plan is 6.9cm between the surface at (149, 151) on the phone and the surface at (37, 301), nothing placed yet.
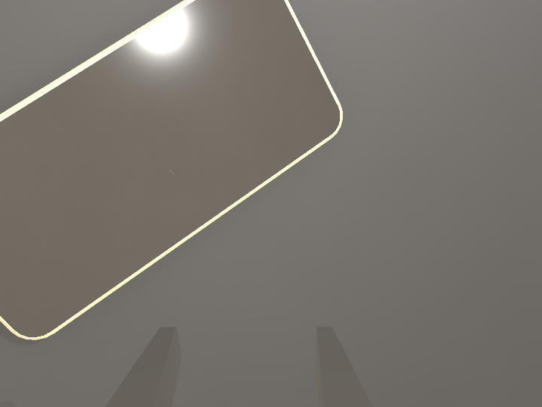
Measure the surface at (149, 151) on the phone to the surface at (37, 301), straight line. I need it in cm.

7.2cm

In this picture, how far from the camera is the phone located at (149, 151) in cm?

18.9cm

